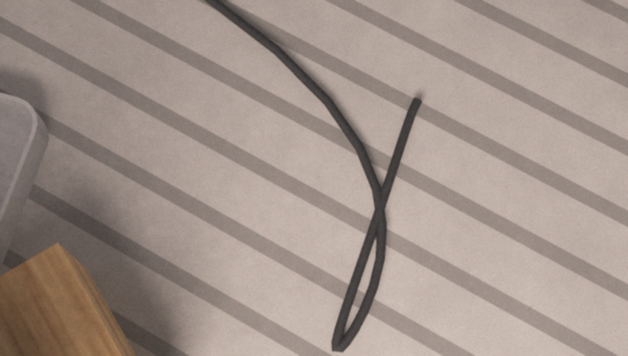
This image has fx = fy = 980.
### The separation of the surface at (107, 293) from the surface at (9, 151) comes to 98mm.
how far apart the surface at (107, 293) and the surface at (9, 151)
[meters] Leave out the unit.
0.098

